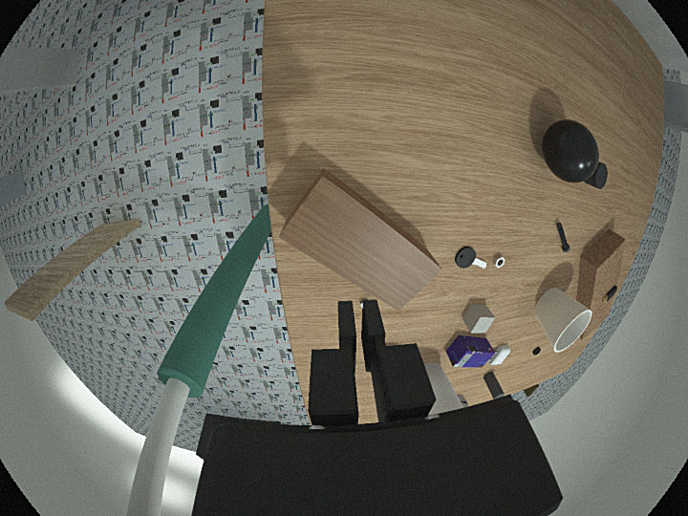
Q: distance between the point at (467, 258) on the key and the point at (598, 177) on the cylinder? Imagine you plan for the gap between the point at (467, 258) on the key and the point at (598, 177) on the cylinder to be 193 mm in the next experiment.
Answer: 221 mm.
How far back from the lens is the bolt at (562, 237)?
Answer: 238 mm.
